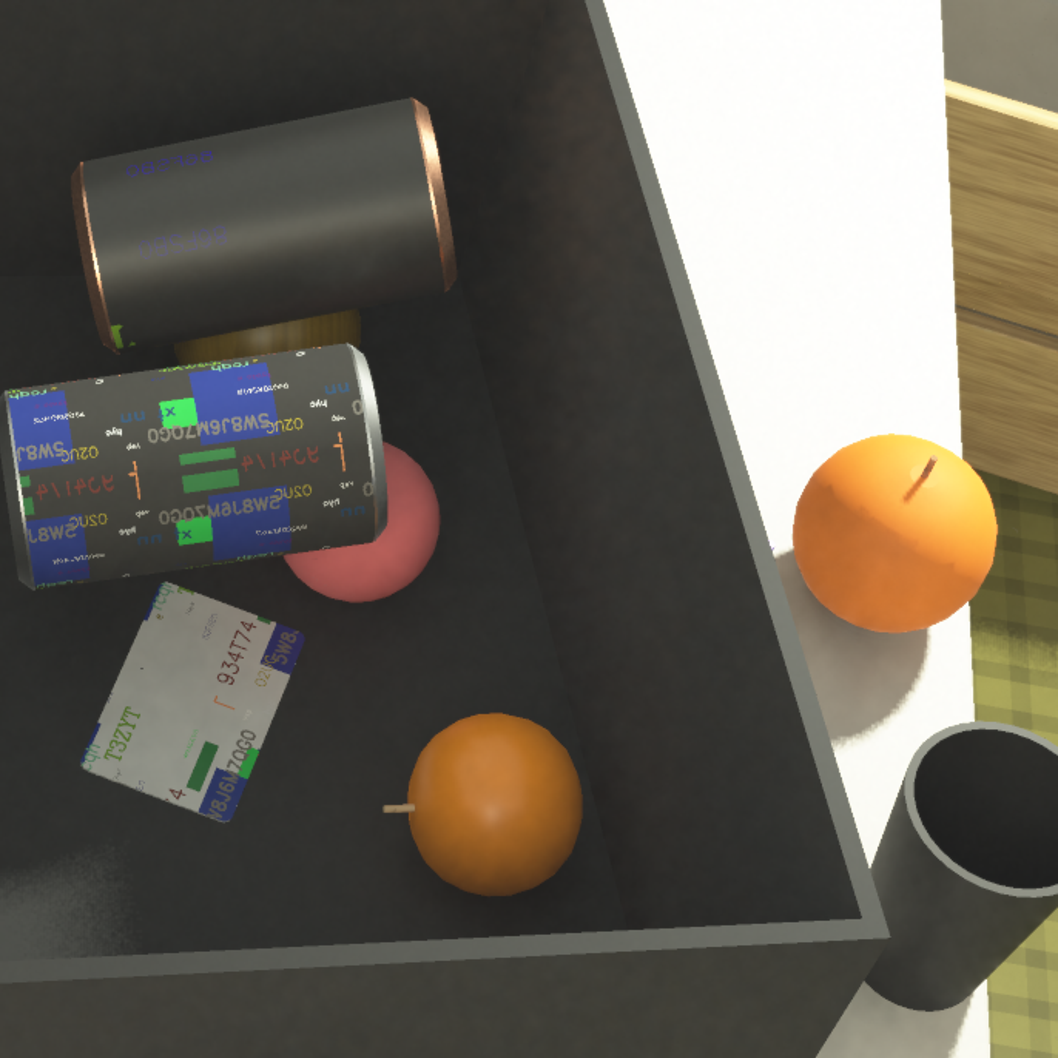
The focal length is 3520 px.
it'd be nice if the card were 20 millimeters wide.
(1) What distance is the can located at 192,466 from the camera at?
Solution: It's about 1125 millimeters away.
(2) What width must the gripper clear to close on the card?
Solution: Close to 54 millimeters.
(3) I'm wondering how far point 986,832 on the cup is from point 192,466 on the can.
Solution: Looks like 291 millimeters.
